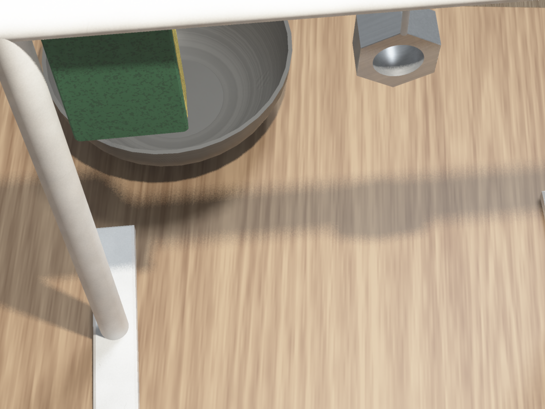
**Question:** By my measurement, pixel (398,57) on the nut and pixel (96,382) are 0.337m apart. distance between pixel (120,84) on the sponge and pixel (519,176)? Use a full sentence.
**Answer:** Measured in 3D, the distance from pixel (120,84) on the sponge to pixel (519,176) is 0.406m.

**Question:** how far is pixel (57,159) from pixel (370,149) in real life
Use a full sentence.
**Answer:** The straight-line distance between pixel (370,149) and pixel (57,159) is 0.341m.

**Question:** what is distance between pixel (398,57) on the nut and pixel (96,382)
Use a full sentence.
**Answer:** The Euclidean distance from pixel (398,57) on the nut to pixel (96,382) measures 0.337m.

